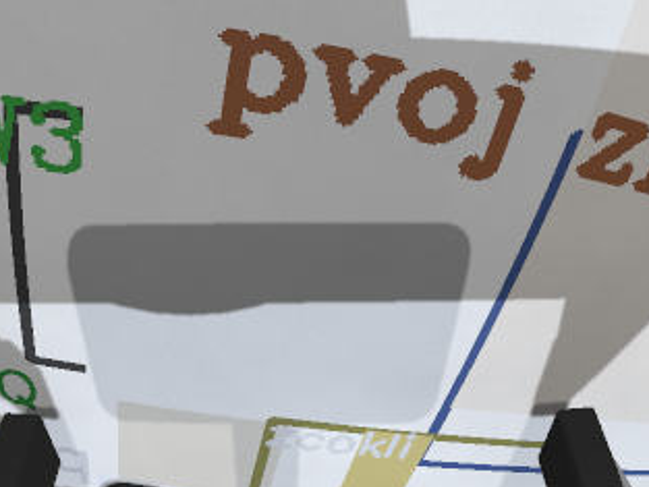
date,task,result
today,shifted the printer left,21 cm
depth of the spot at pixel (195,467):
15 cm
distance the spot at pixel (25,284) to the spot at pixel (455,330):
8.4 cm
